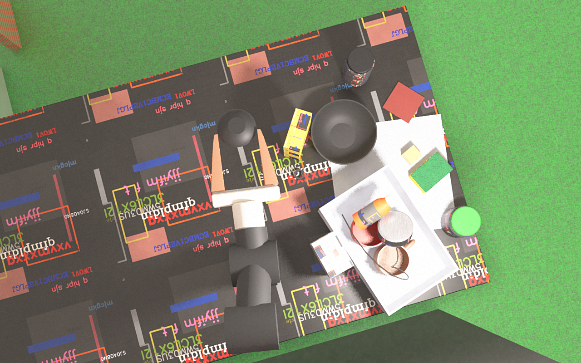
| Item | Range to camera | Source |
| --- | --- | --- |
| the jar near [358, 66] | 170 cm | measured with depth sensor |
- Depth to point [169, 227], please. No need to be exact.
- 181 cm.
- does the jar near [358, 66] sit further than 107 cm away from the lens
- Yes.
